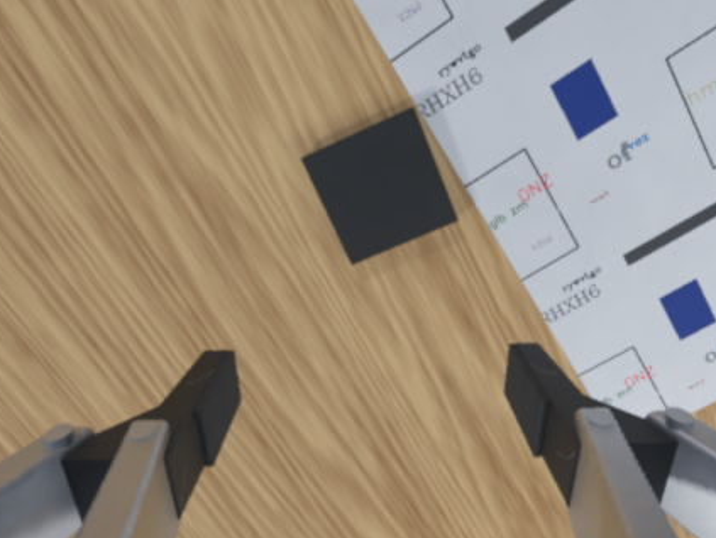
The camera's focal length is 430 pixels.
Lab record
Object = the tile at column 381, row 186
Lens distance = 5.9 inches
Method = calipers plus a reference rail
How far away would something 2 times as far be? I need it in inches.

11.8 inches.

